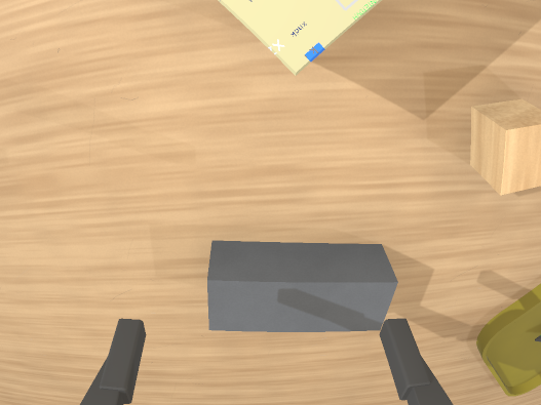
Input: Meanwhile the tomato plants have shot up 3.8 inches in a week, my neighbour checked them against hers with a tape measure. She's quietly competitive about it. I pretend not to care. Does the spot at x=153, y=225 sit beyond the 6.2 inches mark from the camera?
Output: yes
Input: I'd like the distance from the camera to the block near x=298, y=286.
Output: 6.9 inches
